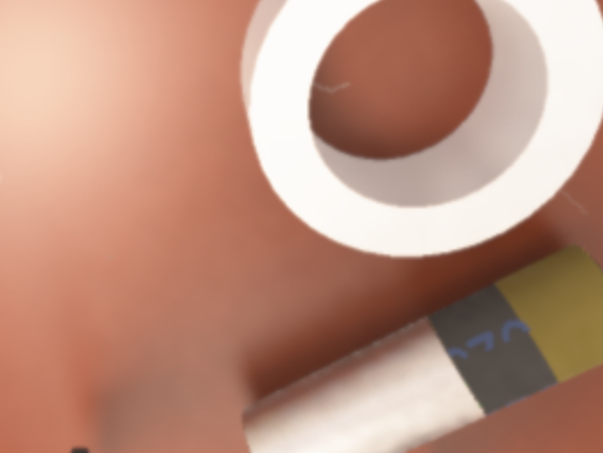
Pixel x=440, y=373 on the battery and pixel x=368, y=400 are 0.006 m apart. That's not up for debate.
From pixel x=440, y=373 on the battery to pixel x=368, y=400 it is 0.006 m.
